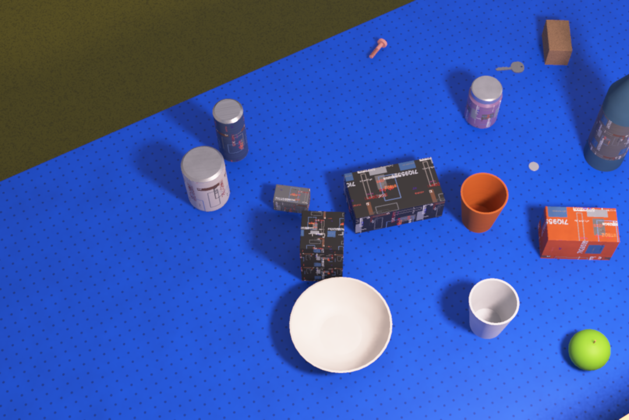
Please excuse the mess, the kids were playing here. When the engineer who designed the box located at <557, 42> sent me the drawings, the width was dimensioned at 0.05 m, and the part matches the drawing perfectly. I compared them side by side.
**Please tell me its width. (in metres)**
0.05 m wide.

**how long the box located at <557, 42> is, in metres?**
It's 0.08 m long.

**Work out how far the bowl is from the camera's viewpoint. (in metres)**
Depth: 1.53 m.

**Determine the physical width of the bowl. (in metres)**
0.16 m

